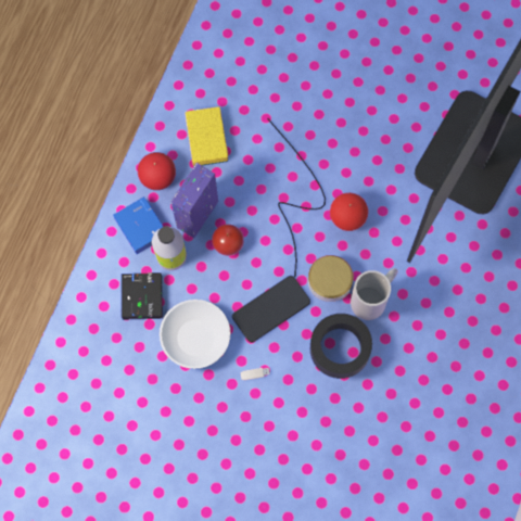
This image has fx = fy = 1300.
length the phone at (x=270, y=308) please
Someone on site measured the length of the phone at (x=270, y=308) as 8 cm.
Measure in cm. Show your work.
Real size ≈ 8.0 cm (given)
So the length is 8.0 cm.
